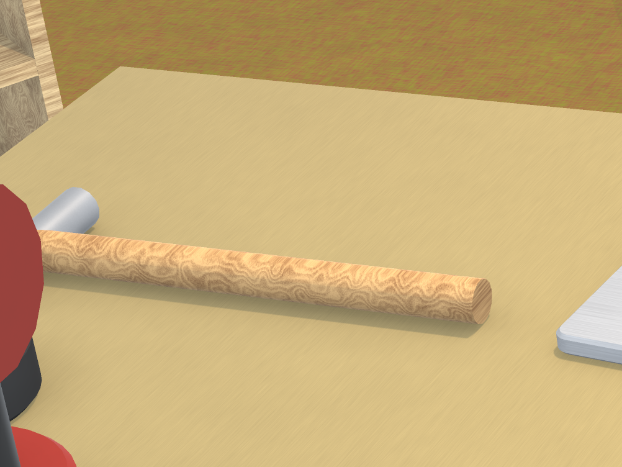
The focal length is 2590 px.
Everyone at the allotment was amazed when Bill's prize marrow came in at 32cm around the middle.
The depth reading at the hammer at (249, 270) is 144.8cm.
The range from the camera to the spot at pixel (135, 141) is 168.1cm.
